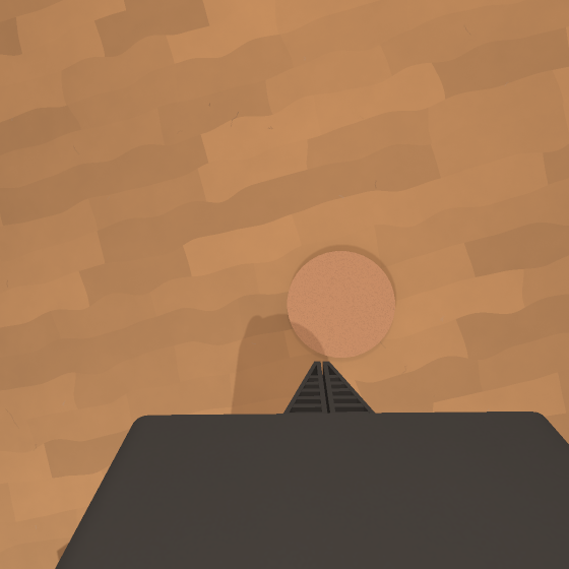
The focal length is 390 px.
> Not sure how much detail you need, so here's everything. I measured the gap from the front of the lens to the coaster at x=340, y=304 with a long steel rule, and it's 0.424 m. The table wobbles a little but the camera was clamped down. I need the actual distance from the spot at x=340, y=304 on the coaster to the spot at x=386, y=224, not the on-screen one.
0.1 m
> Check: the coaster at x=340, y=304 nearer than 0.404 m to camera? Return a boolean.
false
